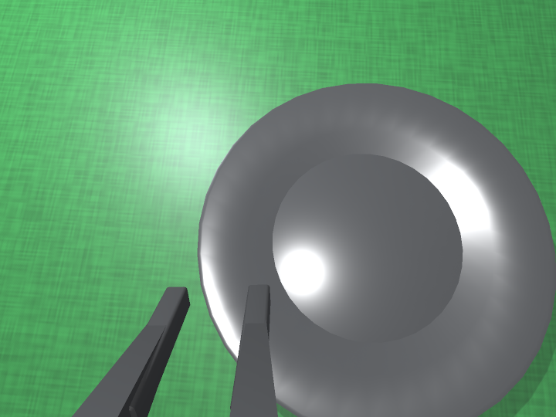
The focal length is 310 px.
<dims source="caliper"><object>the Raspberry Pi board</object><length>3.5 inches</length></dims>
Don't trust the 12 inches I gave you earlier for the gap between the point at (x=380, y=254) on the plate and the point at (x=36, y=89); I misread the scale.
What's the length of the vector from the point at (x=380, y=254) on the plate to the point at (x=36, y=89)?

13.5 inches

